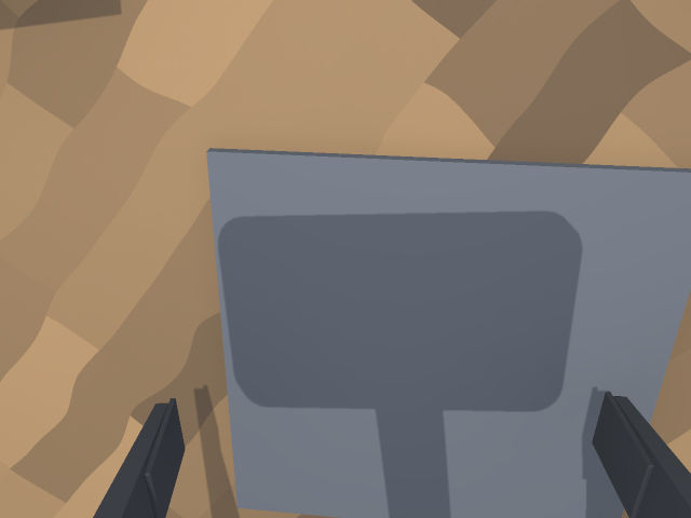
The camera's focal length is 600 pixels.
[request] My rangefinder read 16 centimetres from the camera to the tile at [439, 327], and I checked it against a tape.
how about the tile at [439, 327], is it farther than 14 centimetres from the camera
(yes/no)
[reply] Yes
